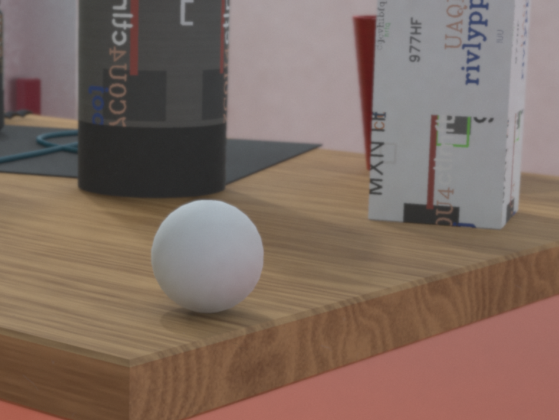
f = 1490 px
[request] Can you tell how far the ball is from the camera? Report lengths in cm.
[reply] 55.3 cm
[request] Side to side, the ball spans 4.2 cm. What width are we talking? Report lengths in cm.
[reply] 4.2 cm
